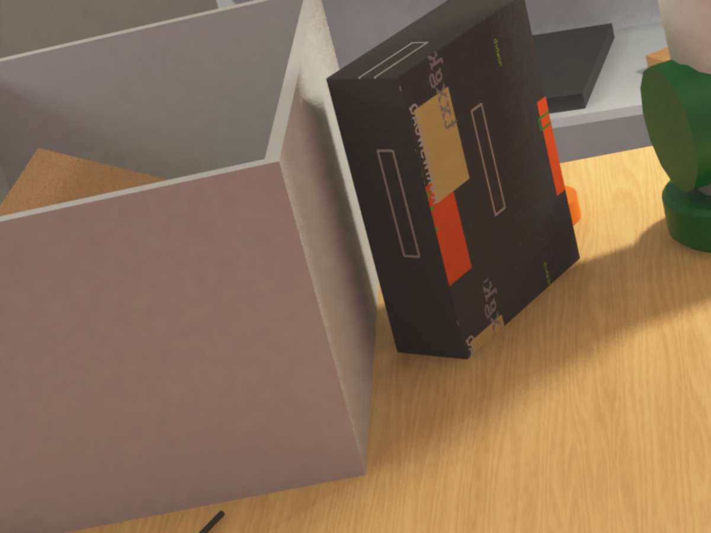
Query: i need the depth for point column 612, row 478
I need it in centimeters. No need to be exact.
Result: about 114 cm
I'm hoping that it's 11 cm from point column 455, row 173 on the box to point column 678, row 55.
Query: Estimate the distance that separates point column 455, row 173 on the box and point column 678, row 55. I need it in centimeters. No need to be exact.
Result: about 20 cm
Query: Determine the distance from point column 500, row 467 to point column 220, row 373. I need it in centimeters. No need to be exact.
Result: about 19 cm
